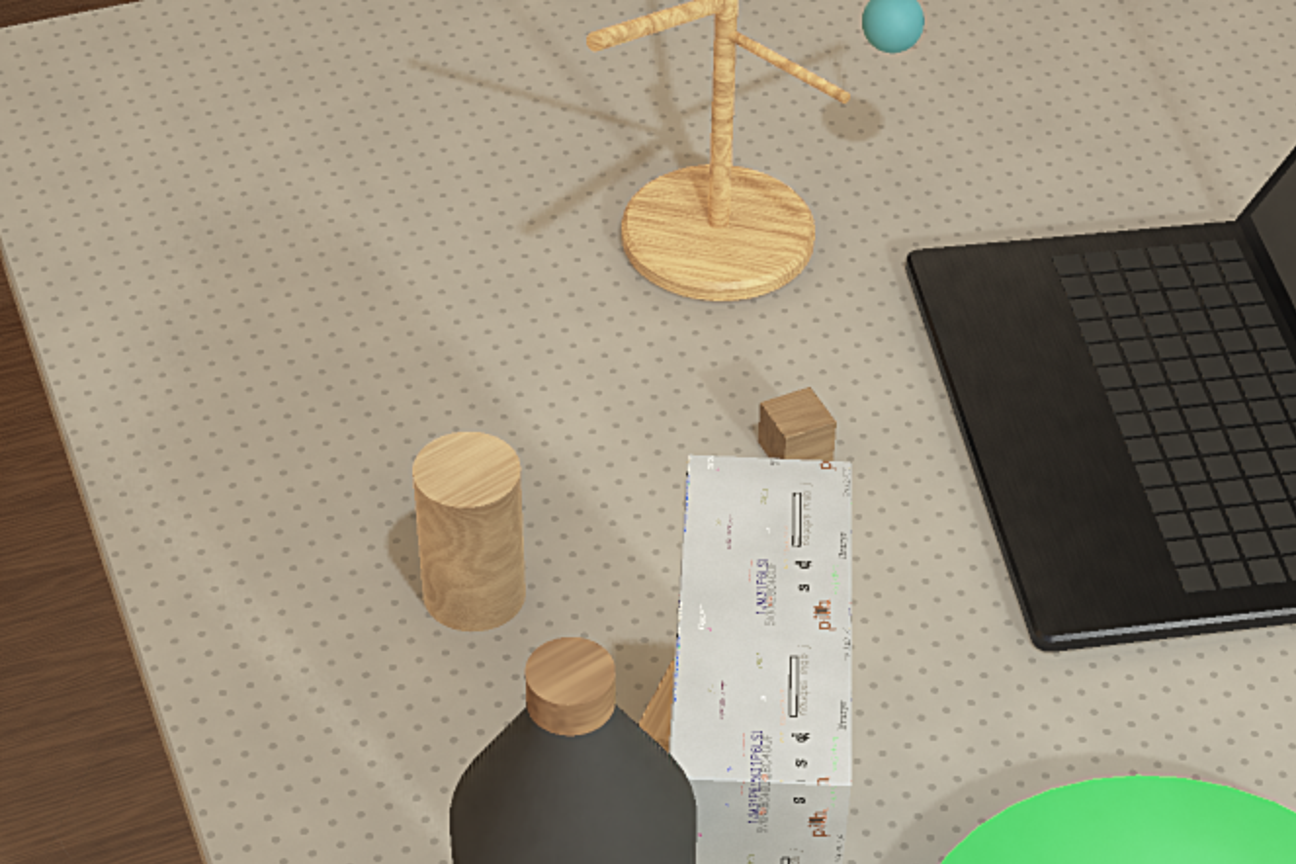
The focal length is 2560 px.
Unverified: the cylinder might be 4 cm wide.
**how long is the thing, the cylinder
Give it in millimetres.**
approx. 101 millimeters

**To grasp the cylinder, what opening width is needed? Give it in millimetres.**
approx. 50 millimeters

